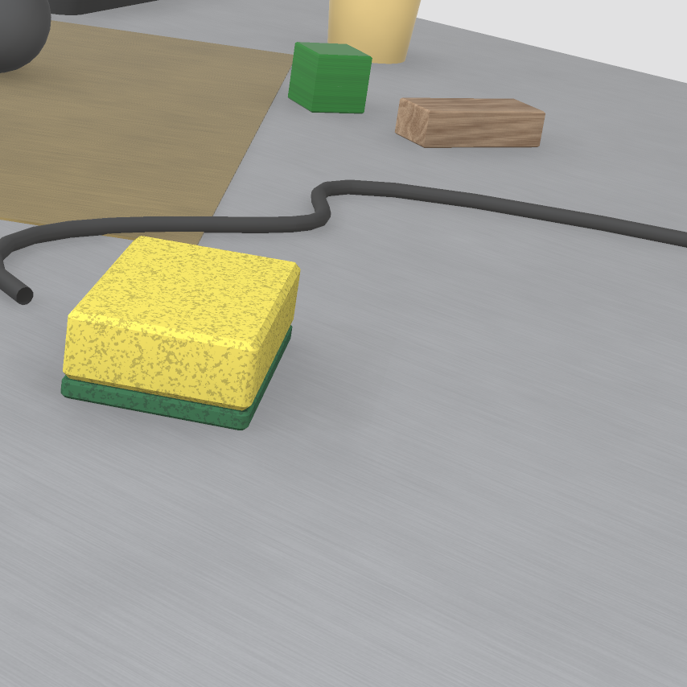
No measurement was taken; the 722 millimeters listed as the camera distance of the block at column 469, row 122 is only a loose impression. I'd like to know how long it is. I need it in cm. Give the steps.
Distance ~ 92.1 cm
Opposite edges: (396, 122), (543, 123)
Apparent span = sqrt((543 - 396)**2 + (123 - 122)**2) = 147 px
Focal length ~ 1790 px
Real span = distance * apparent span / focal length = 92.1 * 147 / 1790 = 7.6 cm
